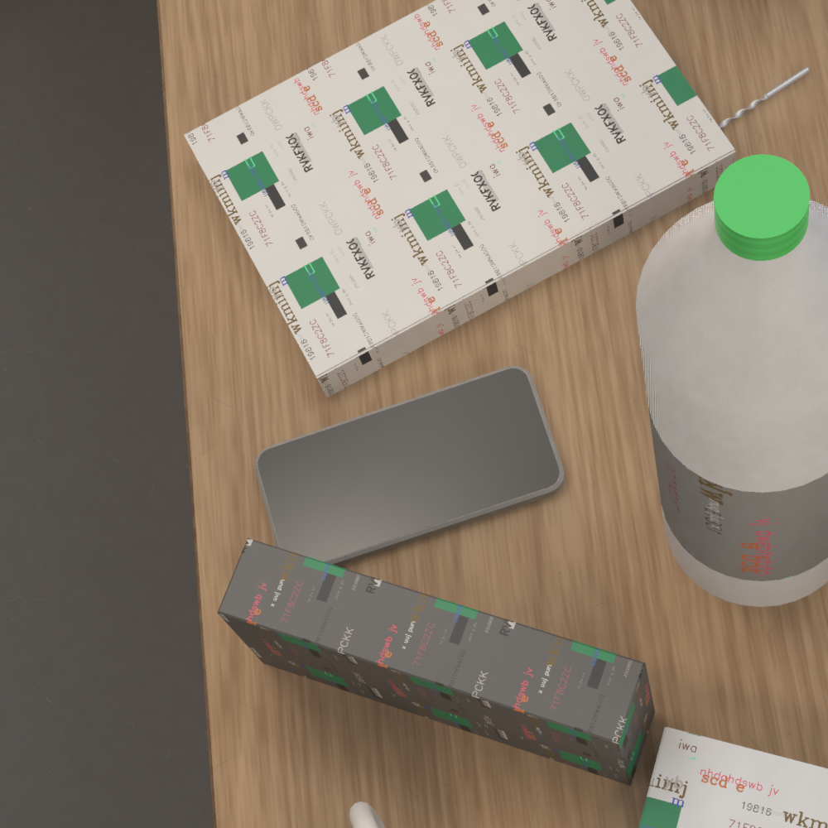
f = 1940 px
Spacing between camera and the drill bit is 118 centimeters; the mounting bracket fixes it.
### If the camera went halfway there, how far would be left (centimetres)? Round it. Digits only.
59

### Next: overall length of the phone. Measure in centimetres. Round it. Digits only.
17

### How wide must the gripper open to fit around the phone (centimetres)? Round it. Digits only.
8

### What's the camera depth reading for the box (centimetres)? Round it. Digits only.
97

